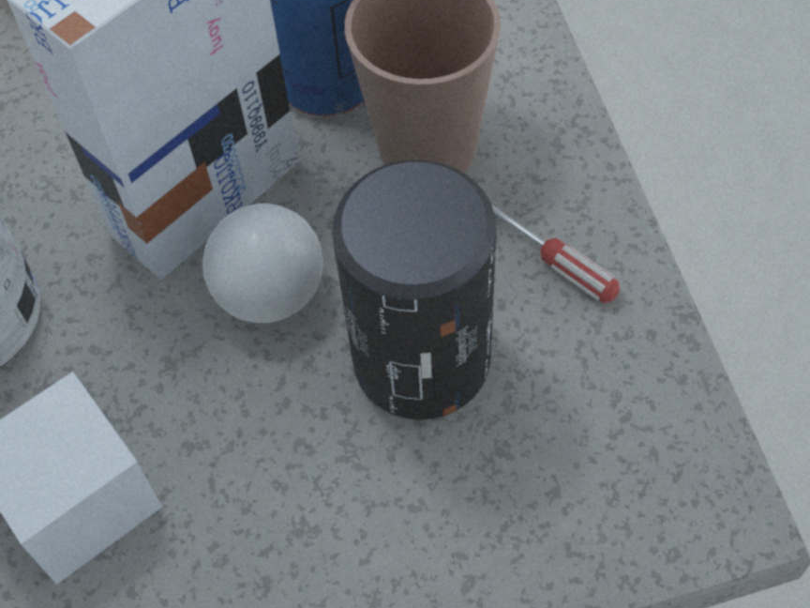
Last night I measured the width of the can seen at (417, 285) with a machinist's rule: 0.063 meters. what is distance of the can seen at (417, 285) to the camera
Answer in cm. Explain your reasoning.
True size: about 6.3 cm (given)
Edges: (342, 295), (493, 284)
Apparent size = sqrt((493 - 342)^2 + (295 - 284)^2) = 151 px
Focal length: about 1220 px
Distance from the camera = focal length * true size / apparent size = 1220 * 6.3 / 151 = 50.9 cm
